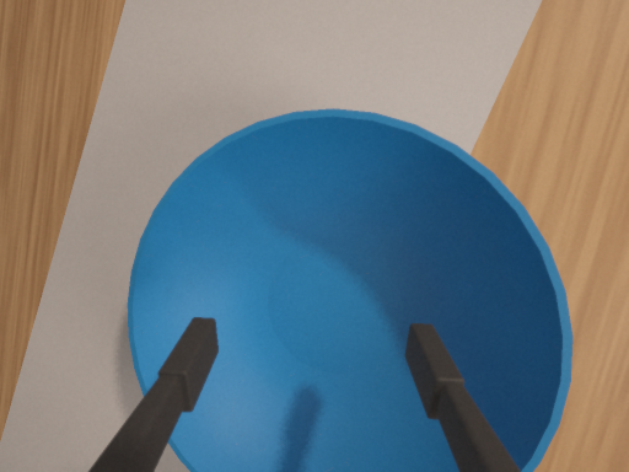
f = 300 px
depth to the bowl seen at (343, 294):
16.6 centimeters
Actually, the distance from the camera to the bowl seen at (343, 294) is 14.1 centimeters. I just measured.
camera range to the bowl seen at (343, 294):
14.1 centimeters
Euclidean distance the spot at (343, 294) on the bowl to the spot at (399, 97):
9.2 centimeters
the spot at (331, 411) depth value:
14 centimeters
